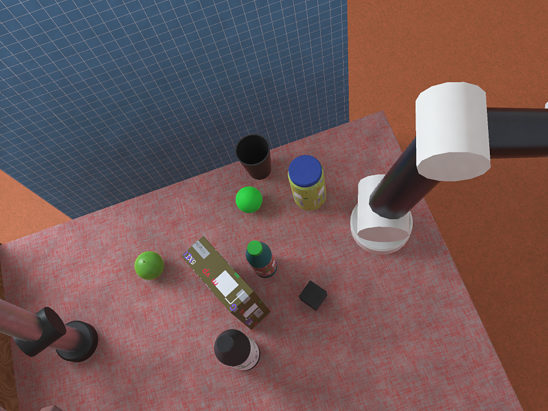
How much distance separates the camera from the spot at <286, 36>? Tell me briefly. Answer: Close to 1421 mm.
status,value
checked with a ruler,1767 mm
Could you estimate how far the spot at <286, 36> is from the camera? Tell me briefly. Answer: Depth: 1767 mm.
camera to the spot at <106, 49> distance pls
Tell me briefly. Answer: 1575 mm.
